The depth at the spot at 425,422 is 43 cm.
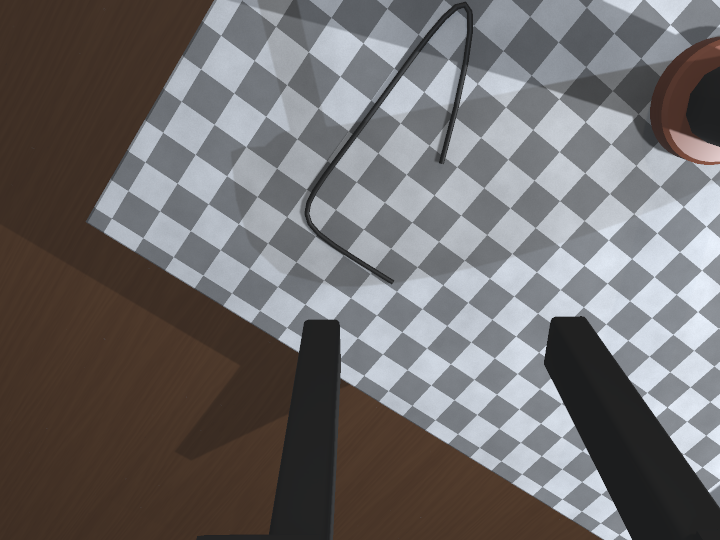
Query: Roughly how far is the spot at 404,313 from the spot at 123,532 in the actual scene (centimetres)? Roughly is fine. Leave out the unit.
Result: 118
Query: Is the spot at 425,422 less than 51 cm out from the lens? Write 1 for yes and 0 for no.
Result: 1
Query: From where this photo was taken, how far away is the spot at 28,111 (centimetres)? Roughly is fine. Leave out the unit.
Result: 90
